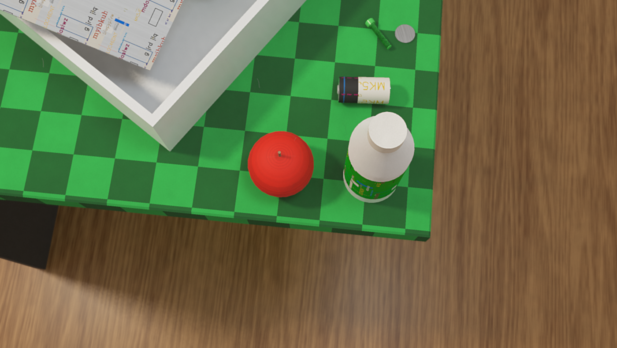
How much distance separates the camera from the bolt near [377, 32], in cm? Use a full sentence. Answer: The distance from the camera to the bolt near [377, 32] is 67.4 cm.
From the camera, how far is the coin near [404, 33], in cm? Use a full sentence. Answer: The range from the camera to the coin near [404, 33] is 67.9 cm.
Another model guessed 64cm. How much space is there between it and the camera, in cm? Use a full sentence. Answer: The z-distance from the camera to the coin near [404, 33] is 67.9 cm.
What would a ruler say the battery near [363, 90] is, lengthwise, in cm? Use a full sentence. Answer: The span of the battery near [363, 90] along its longest direction is 5.1 cm.
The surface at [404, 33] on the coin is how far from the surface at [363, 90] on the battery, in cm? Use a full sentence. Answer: The segment joining the surface at [363, 90] on the battery and the surface at [404, 33] on the coin has a length of 8.9 cm.
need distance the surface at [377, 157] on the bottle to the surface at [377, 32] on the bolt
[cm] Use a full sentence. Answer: The straight-line distance between the surface at [377, 157] on the bottle and the surface at [377, 32] on the bolt is 20 cm.
